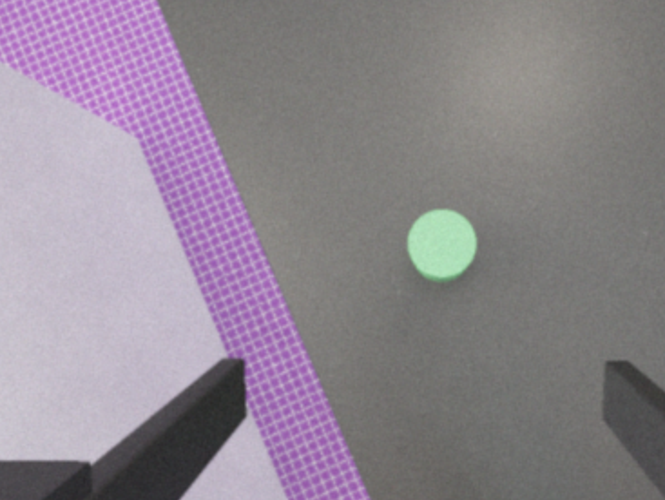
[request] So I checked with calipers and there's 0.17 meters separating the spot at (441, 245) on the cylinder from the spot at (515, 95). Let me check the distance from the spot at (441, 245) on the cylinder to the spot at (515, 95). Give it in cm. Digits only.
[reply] 17
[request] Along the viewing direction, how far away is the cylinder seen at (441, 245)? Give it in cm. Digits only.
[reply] 39.3
